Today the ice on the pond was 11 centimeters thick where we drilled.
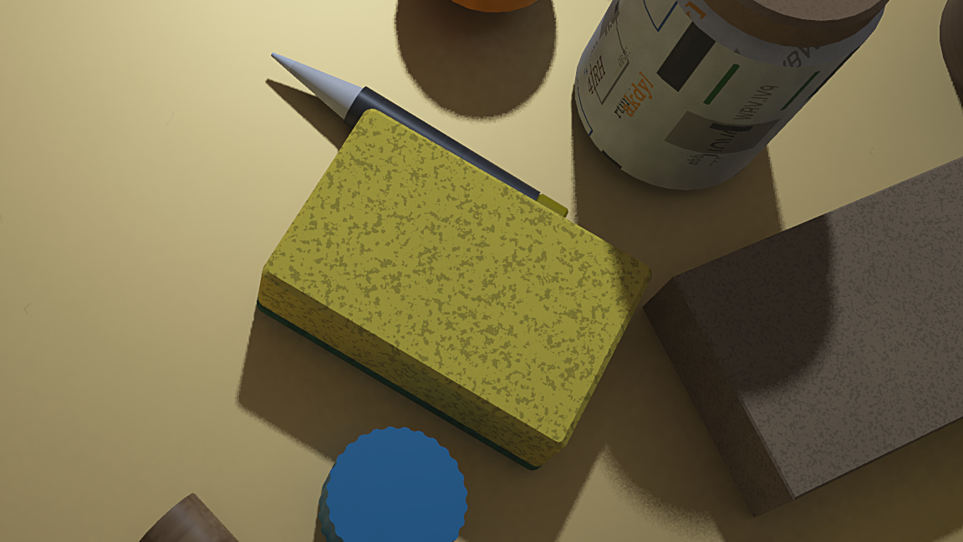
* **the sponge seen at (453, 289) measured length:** 11.4 centimeters.
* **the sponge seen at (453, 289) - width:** 8 centimeters.
